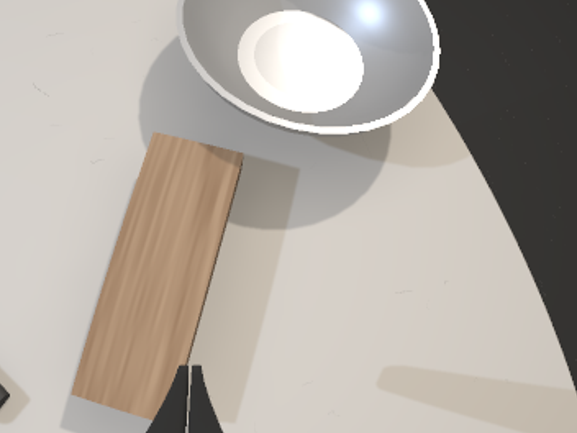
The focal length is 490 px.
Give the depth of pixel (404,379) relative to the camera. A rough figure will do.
21 cm.
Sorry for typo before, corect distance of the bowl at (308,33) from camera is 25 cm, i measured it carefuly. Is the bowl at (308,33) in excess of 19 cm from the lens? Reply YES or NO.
YES.
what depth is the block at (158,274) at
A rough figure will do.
18 cm.
